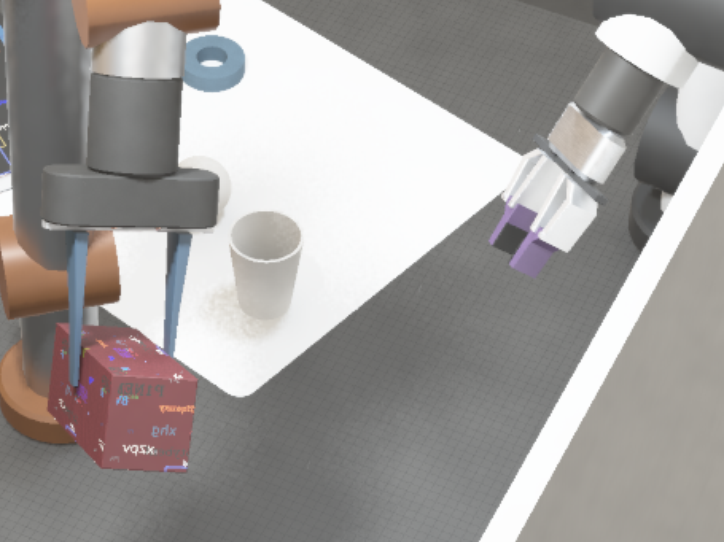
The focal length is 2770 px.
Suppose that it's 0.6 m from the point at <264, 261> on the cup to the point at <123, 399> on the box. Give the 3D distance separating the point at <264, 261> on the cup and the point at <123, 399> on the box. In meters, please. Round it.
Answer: 0.6
